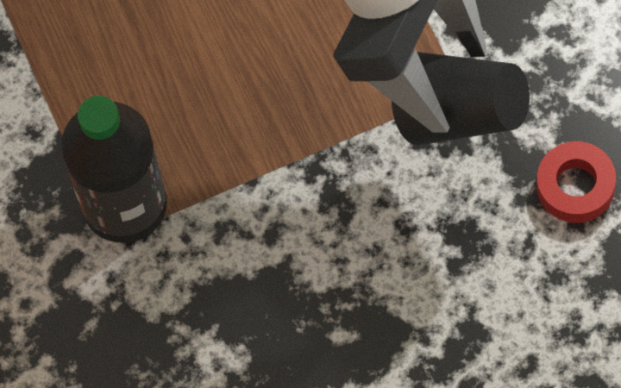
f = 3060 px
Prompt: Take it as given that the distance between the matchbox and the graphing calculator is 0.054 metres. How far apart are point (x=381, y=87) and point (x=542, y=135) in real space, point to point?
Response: approximately 0.22 metres

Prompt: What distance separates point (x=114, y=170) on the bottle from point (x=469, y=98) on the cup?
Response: approximately 0.27 metres

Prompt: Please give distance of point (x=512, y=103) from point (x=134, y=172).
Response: approximately 0.29 metres

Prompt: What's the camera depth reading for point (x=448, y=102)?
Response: approximately 2.3 metres

